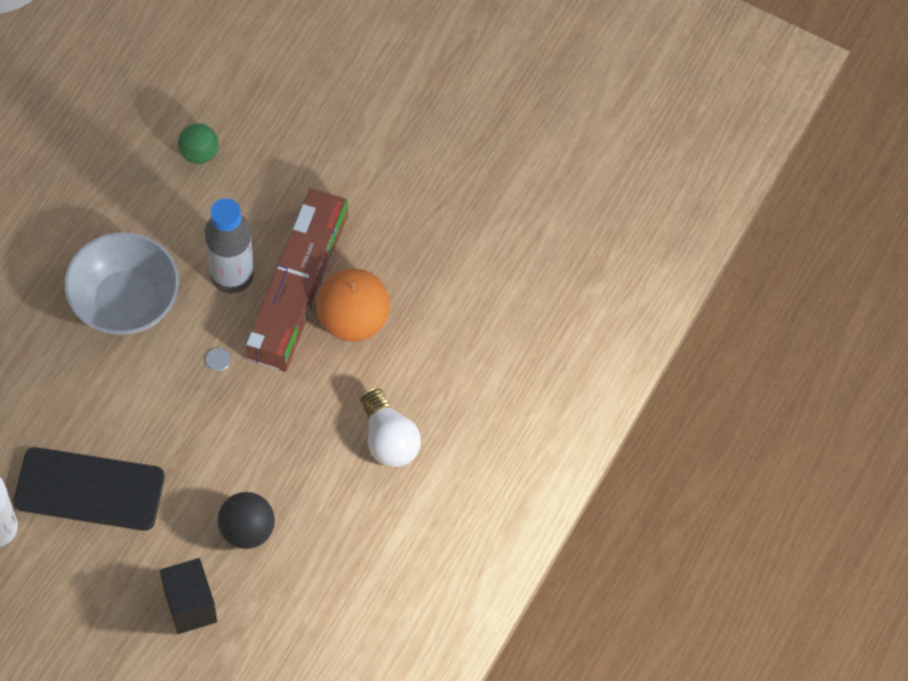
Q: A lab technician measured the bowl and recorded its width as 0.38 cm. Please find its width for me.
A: That 0.38 cm doesn't fit this picture. I'd estimate 11 cm.
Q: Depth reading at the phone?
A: 249 cm
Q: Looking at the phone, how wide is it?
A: 7 cm
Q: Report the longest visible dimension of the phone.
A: 14 cm
